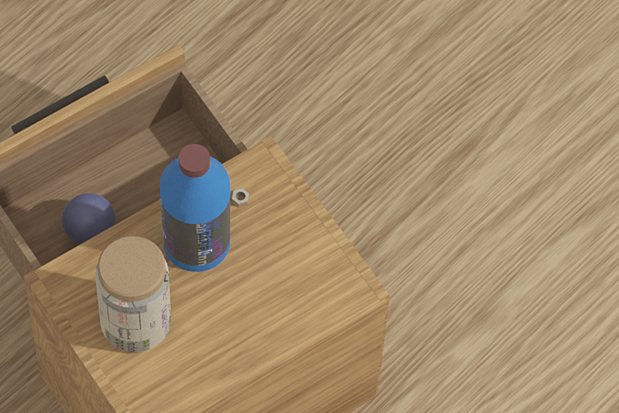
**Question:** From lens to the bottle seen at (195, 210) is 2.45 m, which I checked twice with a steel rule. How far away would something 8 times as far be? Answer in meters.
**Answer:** 19.6 m

